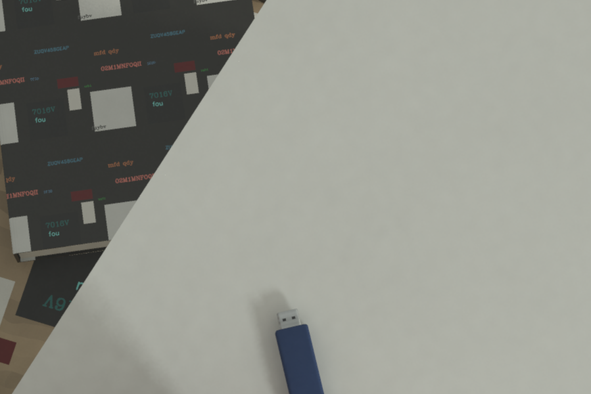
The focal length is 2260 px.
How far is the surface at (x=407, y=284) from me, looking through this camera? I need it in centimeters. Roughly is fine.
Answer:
88 centimetres
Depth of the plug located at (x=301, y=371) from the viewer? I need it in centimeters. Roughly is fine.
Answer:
86 centimetres
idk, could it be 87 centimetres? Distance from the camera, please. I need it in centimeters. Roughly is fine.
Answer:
86 centimetres
